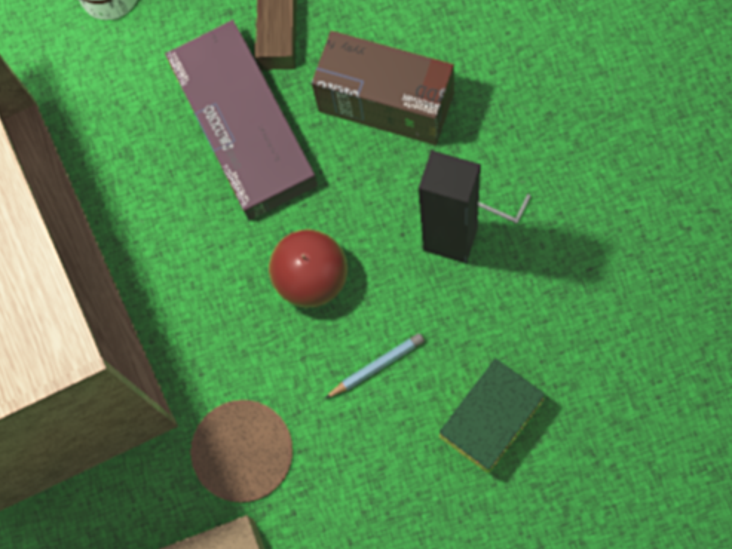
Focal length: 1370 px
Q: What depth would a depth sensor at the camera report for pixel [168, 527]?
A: 1.33 meters or so.
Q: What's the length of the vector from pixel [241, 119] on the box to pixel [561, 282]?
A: Approximately 0.36 meters.
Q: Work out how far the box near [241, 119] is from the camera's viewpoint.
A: 1.4 meters from the camera.
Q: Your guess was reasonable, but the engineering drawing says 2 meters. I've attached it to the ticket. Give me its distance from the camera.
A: The stated value is 2 meters.
